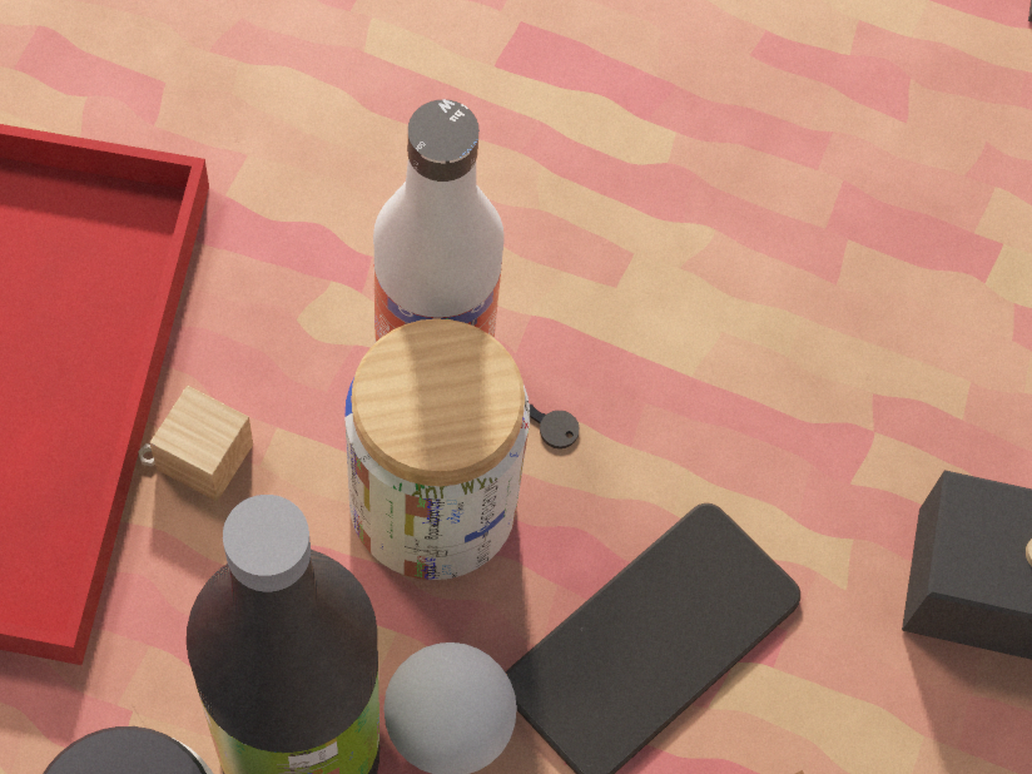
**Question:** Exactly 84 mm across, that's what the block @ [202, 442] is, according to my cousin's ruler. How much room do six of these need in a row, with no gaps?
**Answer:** 504 mm

